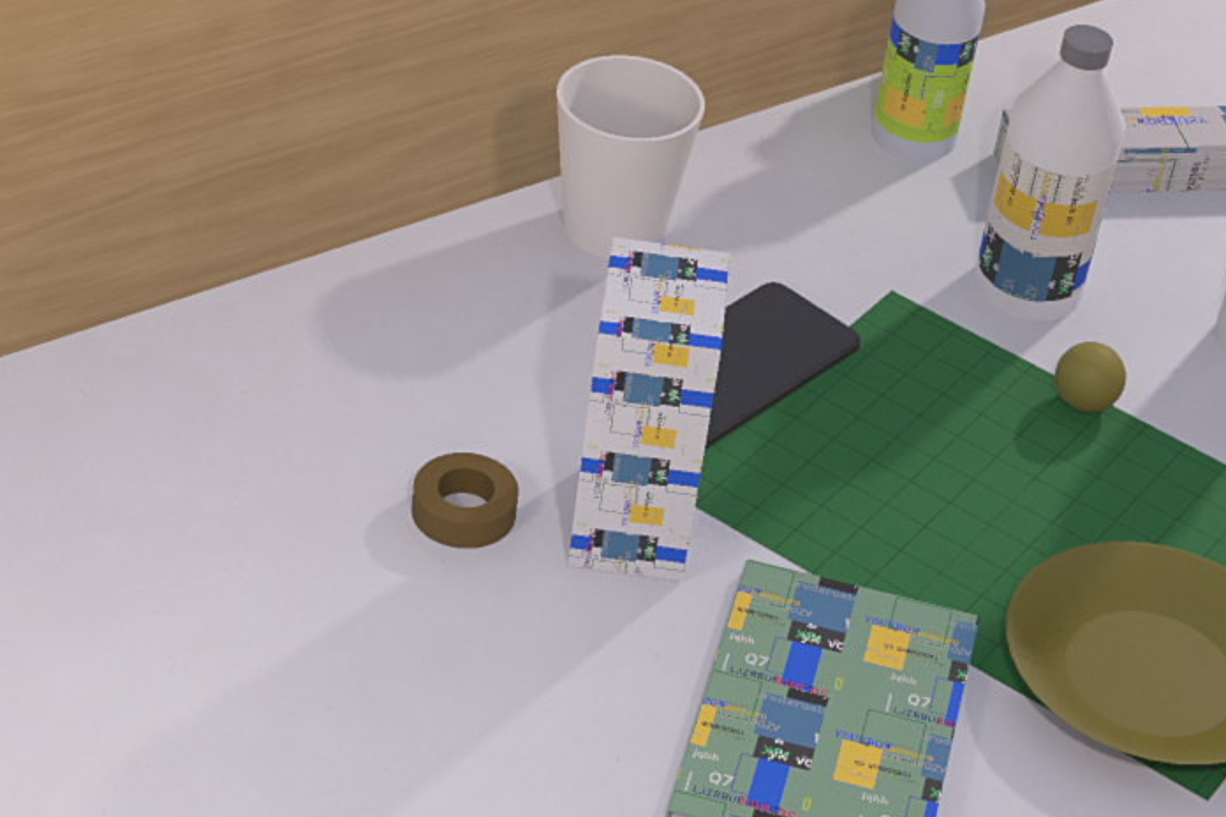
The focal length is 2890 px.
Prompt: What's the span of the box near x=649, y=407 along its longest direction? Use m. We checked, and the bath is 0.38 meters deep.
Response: 0.19 meters

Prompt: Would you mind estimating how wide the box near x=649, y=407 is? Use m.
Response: 0.06 meters

